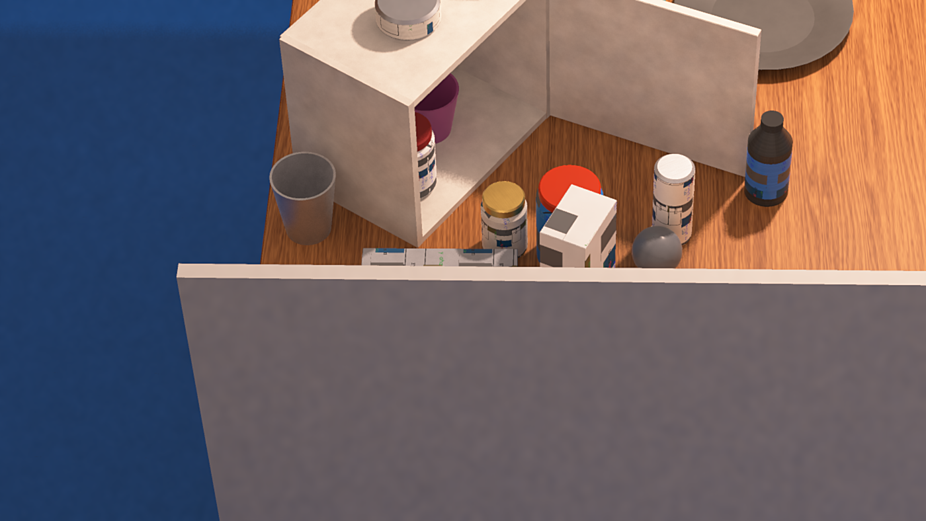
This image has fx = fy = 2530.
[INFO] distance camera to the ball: 3.3m.
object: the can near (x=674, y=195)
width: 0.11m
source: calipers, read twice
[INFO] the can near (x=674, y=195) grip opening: 0.11m.
